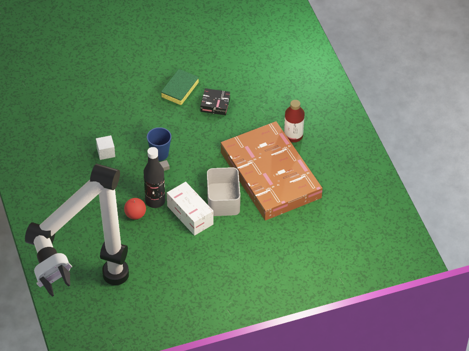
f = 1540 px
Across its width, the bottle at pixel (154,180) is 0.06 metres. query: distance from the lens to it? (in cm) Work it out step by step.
Physical span ≈ 6.0 cm (given)
Edge pixels: (143, 178), (164, 177)
Span in the image = √((164 - 143)² + (178 - 177)²) = 21 px
Depth = focal length · physical span / span in the image = 1540 · 6.0 / 21 = 440.0 cm
